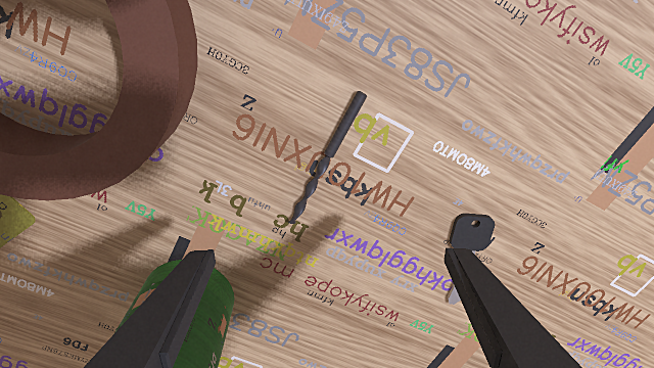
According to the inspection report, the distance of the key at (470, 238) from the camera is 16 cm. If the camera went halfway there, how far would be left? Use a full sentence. Going by the figure you gave, it's 8 cm.
